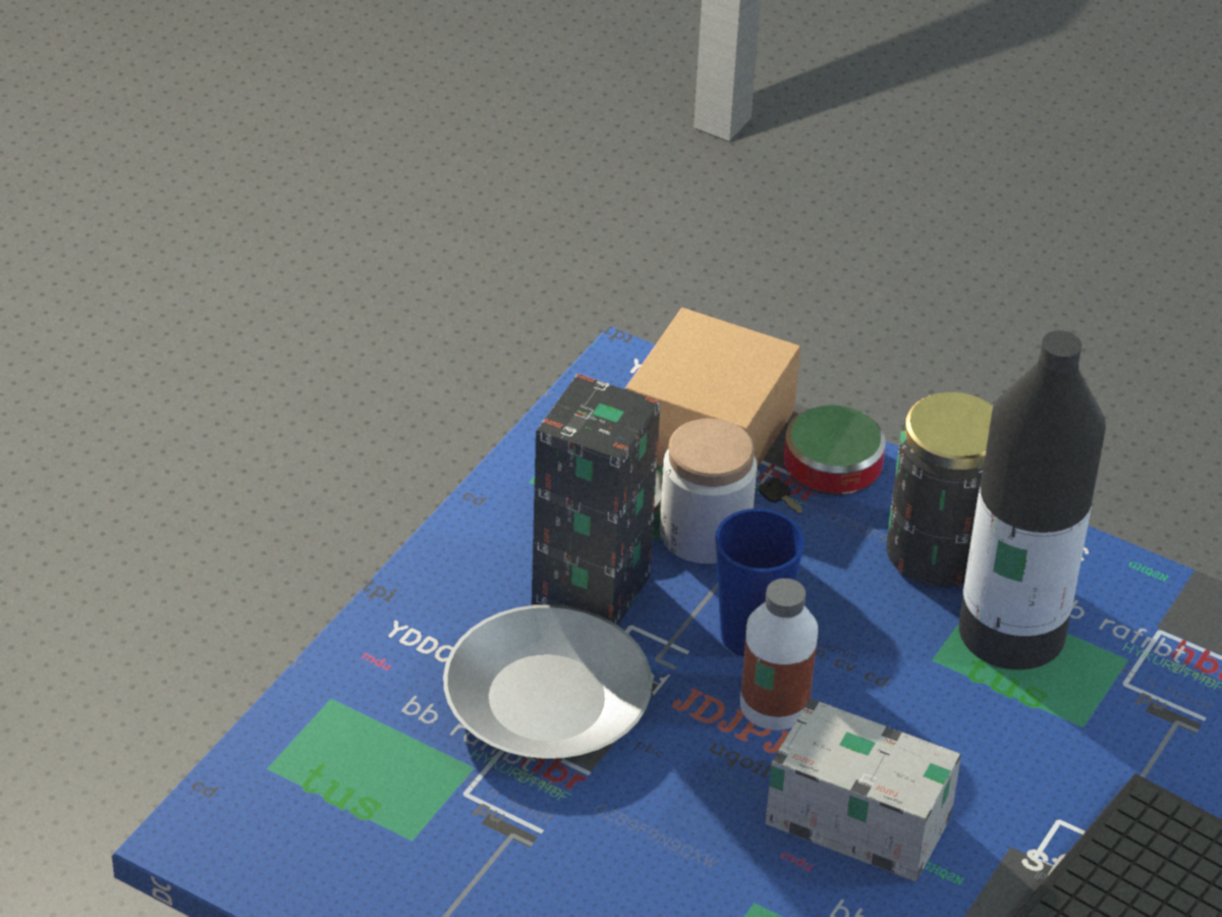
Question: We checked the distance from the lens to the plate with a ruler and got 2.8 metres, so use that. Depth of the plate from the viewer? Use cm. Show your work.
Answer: Depth = 280.0 cm, as given
So the depth is 280.0 cm.
